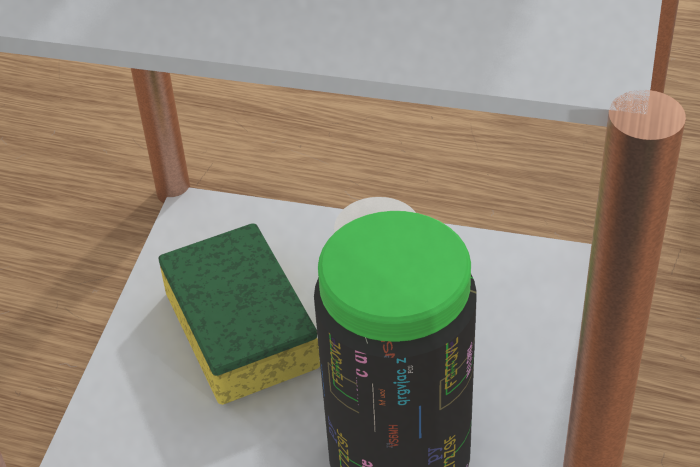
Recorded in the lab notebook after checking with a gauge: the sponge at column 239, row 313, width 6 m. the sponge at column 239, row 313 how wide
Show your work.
6 m can't be right, so I'll go by the picture.
Depth ≈ 68.5 cm
Edge pixels: (186, 336), (292, 286)
Span in pixels = √((292 - 186)² + (336 - 286)²) = 117 px
Focal length ≈ 1330 px
Actual span = depth · span in pixels / focal length = 68.5 · 117 / 1330 = 6.0 cm
